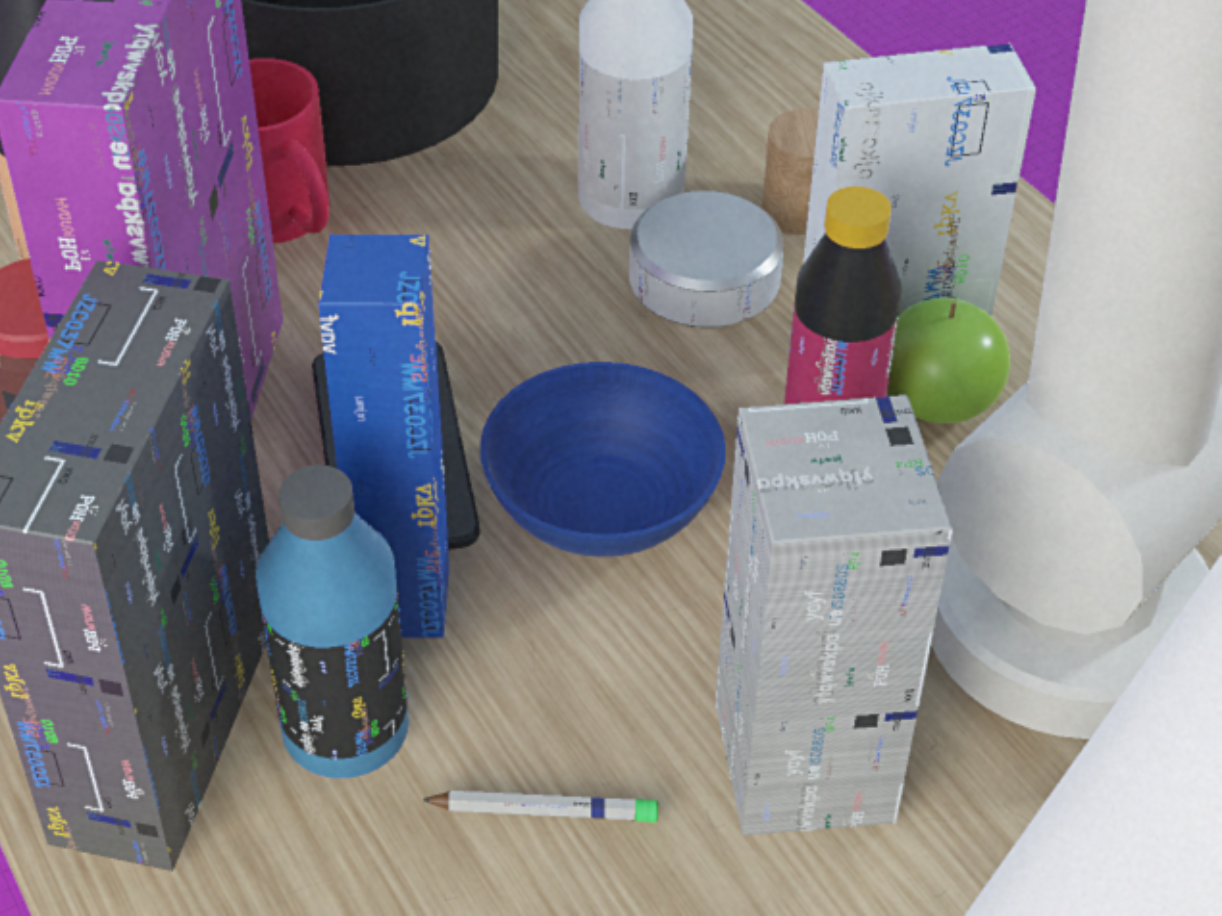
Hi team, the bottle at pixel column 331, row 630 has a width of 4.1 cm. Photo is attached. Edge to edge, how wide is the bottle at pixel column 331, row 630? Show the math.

Physical size ≈ 4.1 cm, as given
Answer: 4.1 cm
